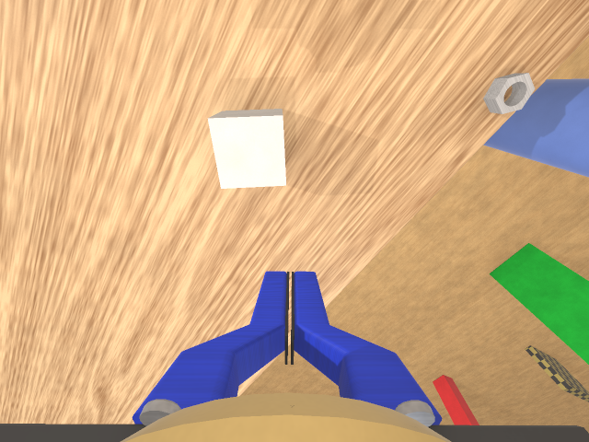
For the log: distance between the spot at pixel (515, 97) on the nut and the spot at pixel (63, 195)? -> 39.8 centimeters.
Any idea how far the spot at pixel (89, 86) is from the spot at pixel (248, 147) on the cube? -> 13.4 centimeters.
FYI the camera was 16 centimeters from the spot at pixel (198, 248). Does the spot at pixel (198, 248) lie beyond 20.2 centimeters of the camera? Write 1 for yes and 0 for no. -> 0
